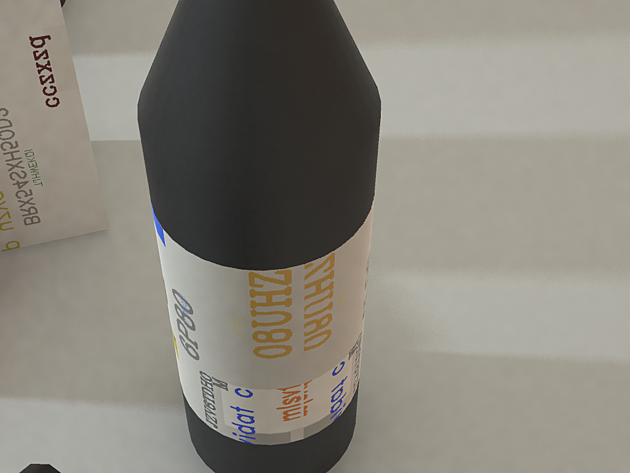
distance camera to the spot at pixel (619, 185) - 55 centimetres
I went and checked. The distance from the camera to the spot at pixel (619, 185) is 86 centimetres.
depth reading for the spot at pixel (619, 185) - 86 centimetres
